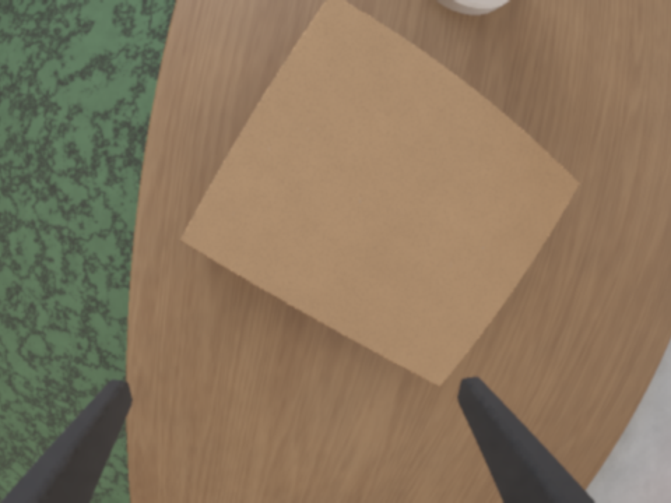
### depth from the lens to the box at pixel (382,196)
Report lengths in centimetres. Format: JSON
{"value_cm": 26.3}

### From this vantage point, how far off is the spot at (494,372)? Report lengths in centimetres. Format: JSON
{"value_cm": 35.8}

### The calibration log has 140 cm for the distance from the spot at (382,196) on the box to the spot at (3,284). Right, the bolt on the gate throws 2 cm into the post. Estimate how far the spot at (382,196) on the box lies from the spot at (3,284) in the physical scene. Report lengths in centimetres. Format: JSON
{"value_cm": 140}

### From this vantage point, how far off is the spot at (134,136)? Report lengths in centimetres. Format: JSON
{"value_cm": 98.2}

